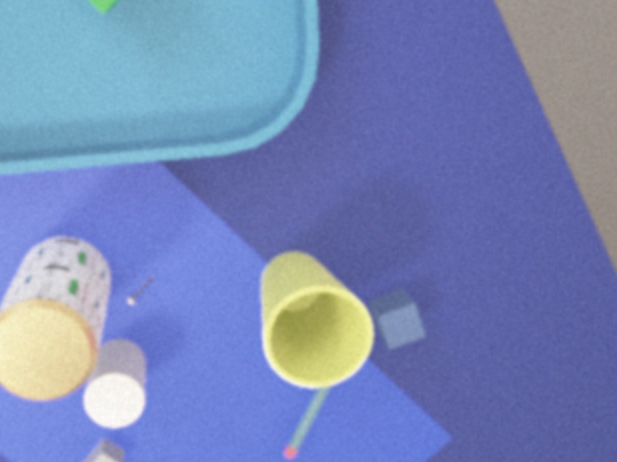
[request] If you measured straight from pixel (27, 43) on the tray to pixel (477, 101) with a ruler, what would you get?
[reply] roughly 12.7 inches
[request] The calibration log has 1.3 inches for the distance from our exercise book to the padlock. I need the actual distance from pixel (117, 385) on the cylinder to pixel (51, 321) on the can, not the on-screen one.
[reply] roughly 4.3 inches
